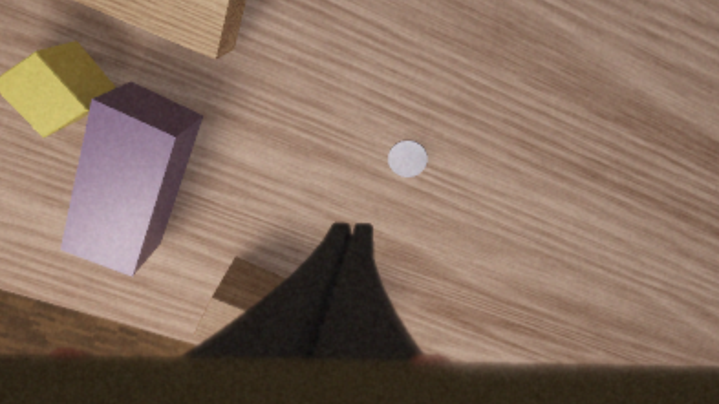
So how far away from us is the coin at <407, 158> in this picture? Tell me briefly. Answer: Depth: 29.8 centimetres.
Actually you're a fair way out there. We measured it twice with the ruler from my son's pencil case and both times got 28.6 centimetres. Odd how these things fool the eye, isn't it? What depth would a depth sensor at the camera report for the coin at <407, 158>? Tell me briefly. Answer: 28.6 centimetres.
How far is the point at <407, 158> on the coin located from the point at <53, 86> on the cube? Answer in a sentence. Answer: It comes to 18.7 centimetres.
